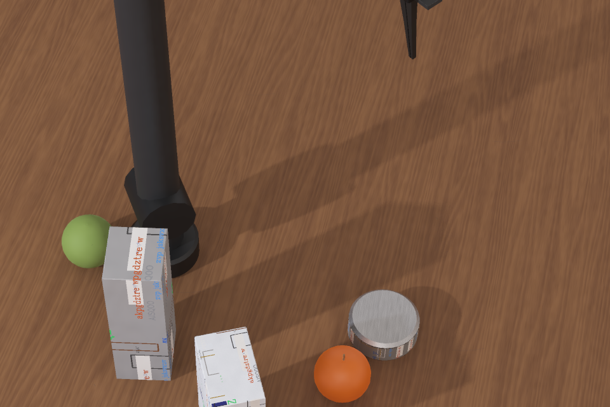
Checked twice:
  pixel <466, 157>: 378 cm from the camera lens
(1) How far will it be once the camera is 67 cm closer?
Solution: Going by the figure you gave, it's 311 cm.
